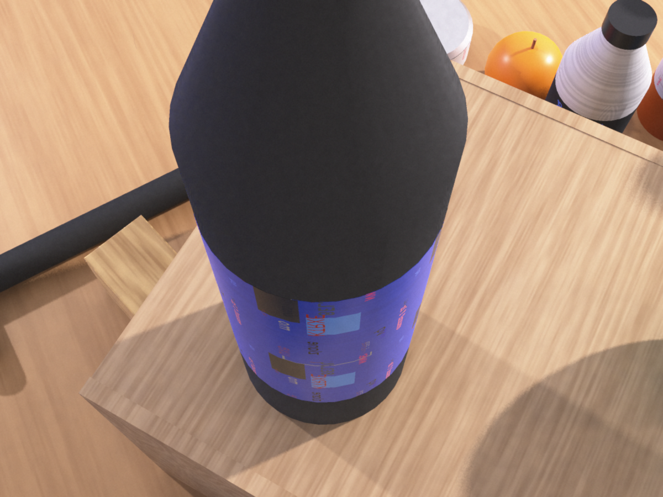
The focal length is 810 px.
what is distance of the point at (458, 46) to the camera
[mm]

Roughly 652 mm.

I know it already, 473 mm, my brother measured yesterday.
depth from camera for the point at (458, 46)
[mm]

473 mm.

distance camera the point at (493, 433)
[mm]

Roughly 258 mm.

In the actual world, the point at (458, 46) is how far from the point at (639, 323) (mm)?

Roughly 247 mm.

